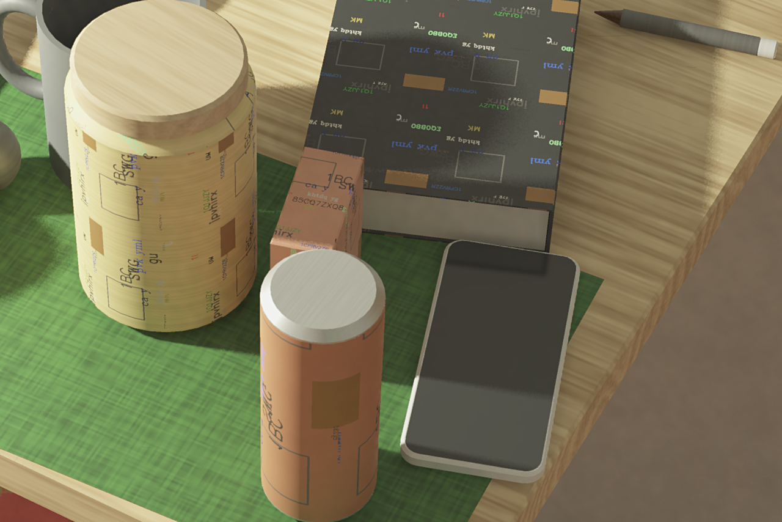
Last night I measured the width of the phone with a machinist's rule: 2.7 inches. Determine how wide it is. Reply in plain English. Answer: In reality, the phone is 2.7 inches wide.
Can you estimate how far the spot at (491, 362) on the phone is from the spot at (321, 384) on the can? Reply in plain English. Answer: Going straight from the spot at (321, 384) on the can to the spot at (491, 362) on the phone covers 6.2 inches.
